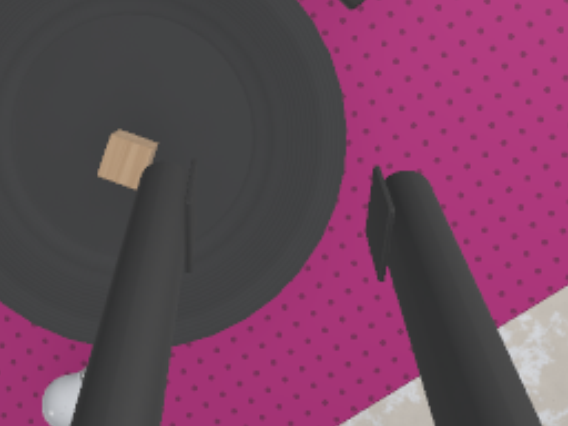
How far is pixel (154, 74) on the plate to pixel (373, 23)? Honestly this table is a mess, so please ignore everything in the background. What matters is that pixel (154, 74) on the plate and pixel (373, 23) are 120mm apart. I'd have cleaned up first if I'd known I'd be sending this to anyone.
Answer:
120mm
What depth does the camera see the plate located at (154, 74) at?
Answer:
336mm
